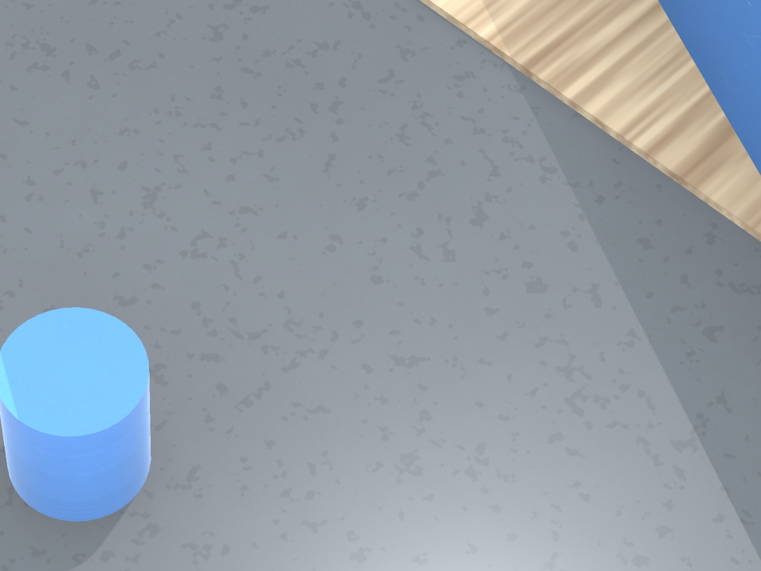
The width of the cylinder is 2.3cm.
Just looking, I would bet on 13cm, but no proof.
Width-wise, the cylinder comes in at 2.3cm.
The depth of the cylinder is 29.2cm.
